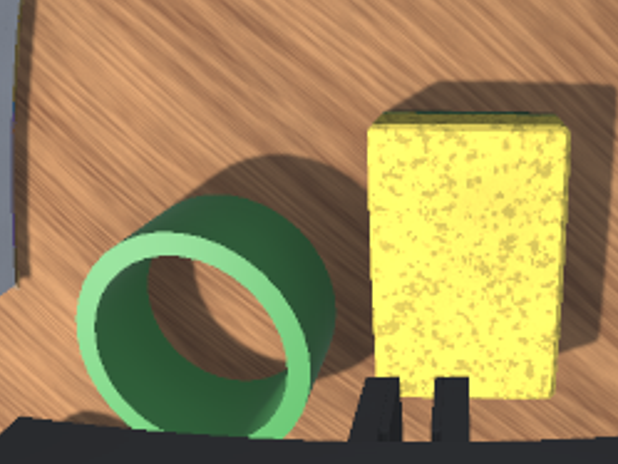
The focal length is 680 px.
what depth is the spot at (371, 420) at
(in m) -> 0.112 m.
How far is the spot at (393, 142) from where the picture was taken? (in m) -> 0.217 m.
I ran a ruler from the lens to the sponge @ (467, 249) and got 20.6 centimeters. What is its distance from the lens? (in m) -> 0.206 m.
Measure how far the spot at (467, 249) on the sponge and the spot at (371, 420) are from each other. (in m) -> 0.112 m.
